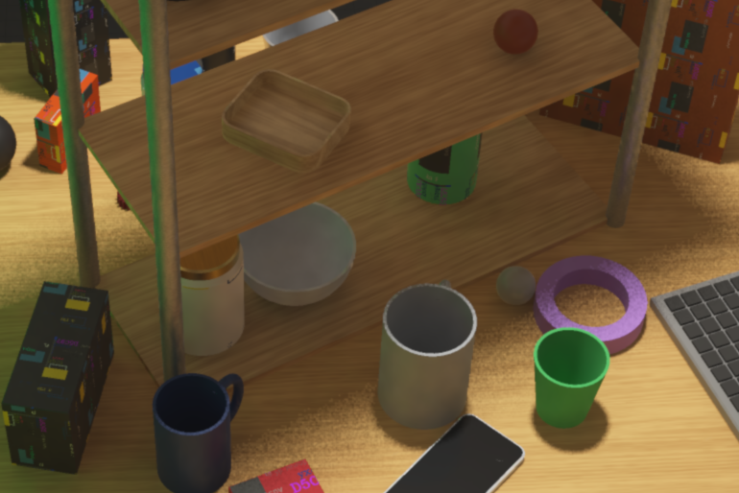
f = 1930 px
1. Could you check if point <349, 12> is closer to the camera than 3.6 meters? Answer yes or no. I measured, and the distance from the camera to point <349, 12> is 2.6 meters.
yes
